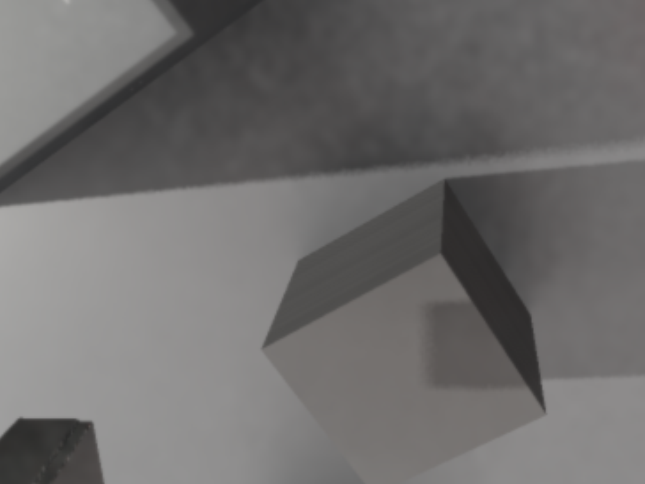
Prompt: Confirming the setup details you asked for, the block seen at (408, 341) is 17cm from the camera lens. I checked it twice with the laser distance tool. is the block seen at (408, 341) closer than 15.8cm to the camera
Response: No

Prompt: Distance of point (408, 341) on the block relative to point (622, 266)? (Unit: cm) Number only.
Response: 6.7

